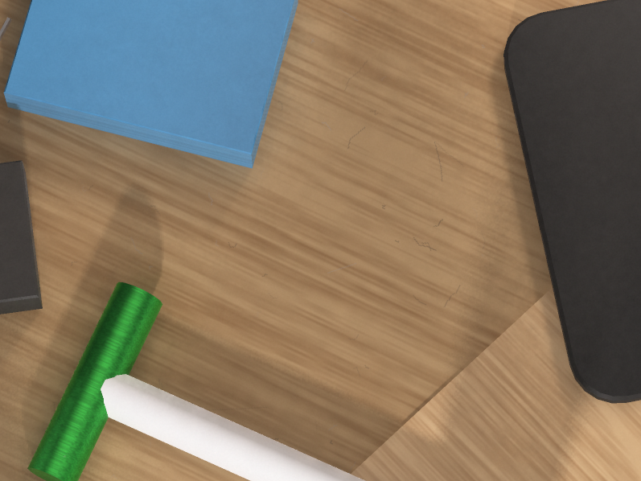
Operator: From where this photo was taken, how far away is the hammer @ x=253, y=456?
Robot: 1.9 m
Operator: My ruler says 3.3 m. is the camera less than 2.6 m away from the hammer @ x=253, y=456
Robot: No
